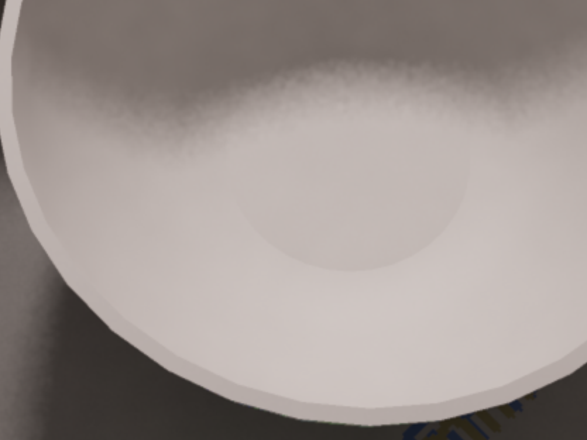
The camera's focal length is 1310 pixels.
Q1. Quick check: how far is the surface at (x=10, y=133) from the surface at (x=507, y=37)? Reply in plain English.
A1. Just about 11.8cm.

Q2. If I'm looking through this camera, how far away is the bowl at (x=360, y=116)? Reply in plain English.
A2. Its depth is about 29.8cm.

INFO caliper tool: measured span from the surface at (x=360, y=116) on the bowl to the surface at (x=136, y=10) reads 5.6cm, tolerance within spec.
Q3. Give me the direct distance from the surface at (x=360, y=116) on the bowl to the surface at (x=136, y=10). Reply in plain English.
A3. That's given as 5.6cm.

